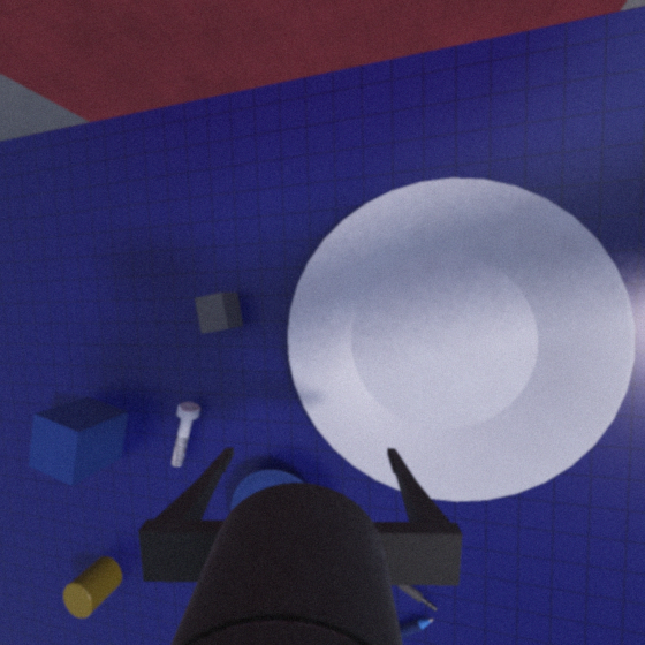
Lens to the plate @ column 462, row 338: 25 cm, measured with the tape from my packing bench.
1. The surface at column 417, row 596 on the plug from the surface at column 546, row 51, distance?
42.2 cm
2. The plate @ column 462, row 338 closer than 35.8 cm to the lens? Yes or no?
yes
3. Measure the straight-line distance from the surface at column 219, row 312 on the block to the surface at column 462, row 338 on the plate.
19.6 cm
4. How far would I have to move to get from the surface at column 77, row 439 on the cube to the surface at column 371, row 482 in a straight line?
26.2 cm
